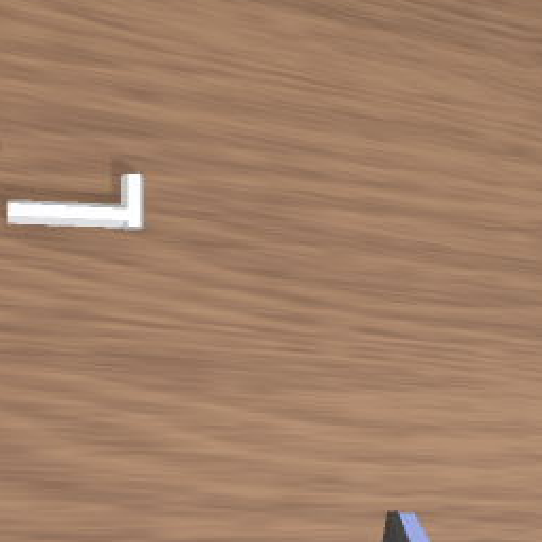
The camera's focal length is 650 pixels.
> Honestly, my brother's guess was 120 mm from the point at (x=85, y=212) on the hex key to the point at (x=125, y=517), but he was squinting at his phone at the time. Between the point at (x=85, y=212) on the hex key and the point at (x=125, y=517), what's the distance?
around 99 mm
